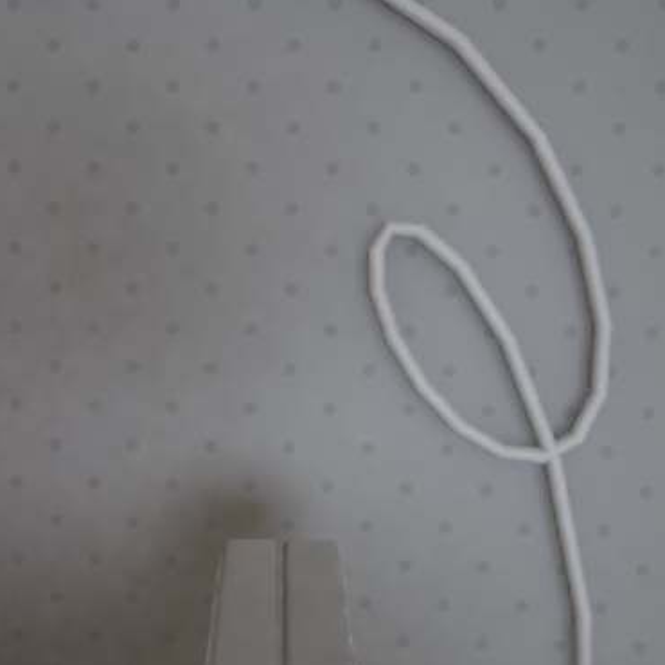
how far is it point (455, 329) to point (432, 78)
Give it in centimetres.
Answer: 4.6 cm
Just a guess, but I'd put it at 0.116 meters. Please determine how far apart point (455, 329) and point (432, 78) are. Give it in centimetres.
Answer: 4.6 cm
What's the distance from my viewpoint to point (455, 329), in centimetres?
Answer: 12 cm
